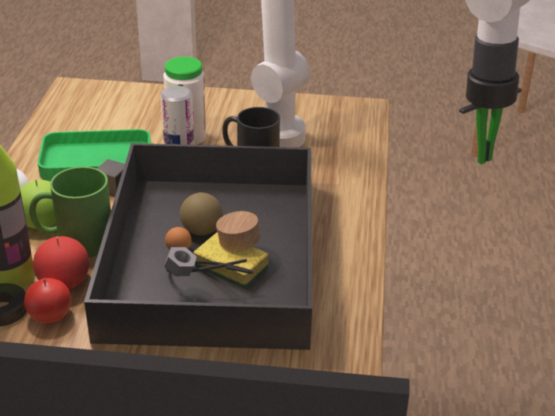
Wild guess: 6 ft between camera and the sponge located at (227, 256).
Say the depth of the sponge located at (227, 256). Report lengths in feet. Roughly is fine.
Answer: 5 ft
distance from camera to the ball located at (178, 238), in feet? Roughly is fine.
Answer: 5 ft
